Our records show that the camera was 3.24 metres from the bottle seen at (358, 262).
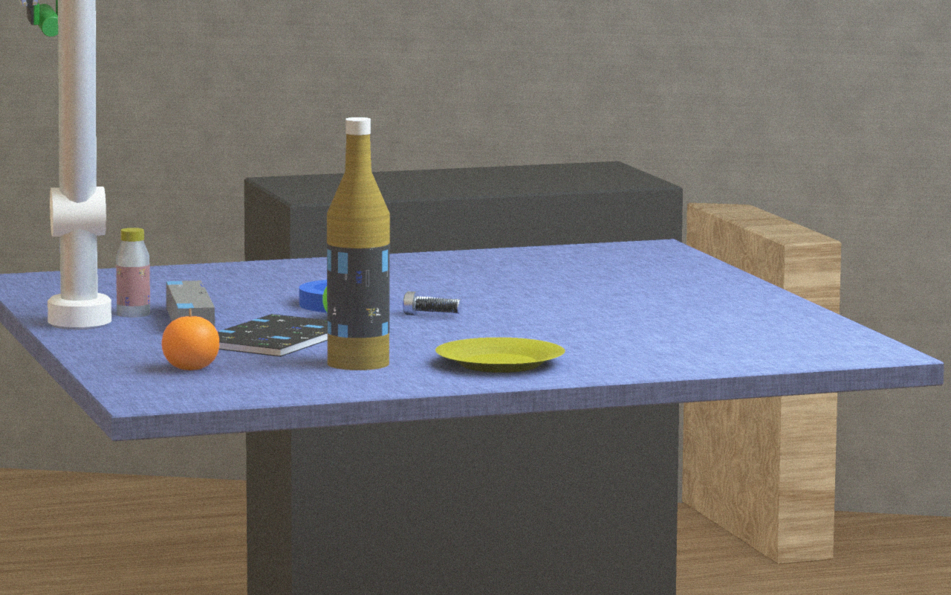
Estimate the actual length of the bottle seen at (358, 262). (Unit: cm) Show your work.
Depth ≈ 324.0 cm (as stated)
Edges: (358, 117), (358, 370)
Size in pixels = 370 − 117 = 253 px
Focal length ≈ 3400 px
True size = depth × size in pixels / focal length = 324.0 × 253 / 3400 = 24.1 cm
